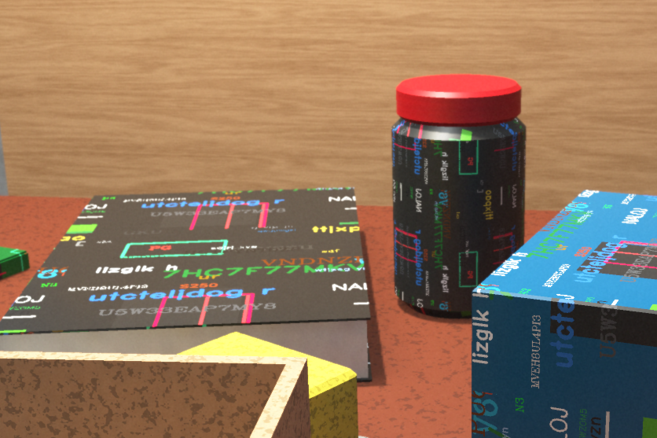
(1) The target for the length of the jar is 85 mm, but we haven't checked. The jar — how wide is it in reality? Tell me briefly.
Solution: Just about 59 mm.
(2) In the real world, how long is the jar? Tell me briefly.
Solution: That's around 110 mm.
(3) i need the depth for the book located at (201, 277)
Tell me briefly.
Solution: Close to 498 mm.
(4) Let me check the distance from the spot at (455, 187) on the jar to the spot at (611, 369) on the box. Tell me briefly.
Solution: Close to 190 mm.
